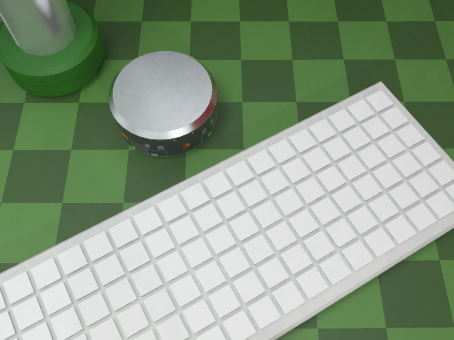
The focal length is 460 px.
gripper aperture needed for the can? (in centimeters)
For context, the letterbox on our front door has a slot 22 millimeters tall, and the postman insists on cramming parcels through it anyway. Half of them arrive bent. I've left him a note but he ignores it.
In reality, the can is 8.3 cm wide.

